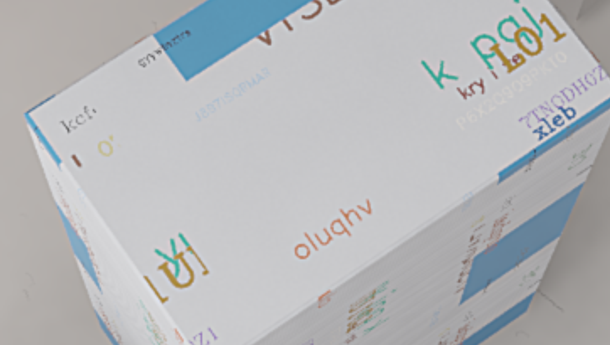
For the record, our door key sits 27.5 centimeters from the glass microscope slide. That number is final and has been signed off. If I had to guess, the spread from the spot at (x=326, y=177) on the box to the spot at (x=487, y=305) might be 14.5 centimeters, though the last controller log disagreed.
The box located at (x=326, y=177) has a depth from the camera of 39.1 centimeters.
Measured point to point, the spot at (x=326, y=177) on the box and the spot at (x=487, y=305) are 13.1 centimeters apart.
